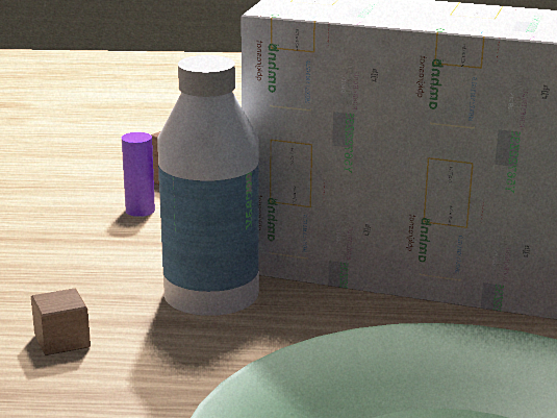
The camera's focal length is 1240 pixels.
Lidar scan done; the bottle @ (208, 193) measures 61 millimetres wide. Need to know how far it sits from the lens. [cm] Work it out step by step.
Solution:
True size ≈ 6.1 cm (your figure)
Endpoints: (159, 185), (257, 185)
Size in pixels = 257 - 159 = 98 px
Distance = focal length · true size / size in pixels = 1240 · 6.1 / 98 = 77.2 cm
